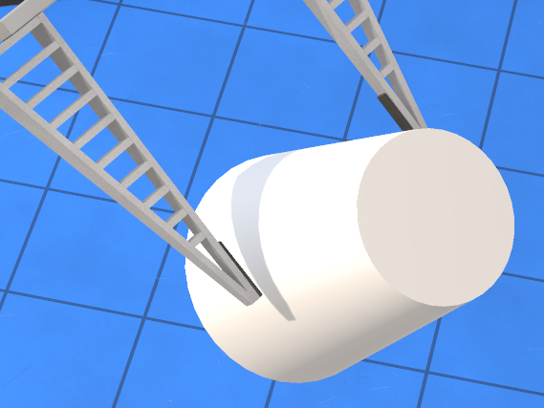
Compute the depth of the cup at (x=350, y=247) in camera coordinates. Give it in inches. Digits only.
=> 29.7
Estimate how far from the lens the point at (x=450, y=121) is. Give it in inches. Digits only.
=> 43.4
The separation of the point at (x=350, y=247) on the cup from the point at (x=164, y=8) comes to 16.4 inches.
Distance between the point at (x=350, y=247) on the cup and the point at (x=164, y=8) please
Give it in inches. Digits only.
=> 16.4
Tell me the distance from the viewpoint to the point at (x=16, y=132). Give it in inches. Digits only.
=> 43.4
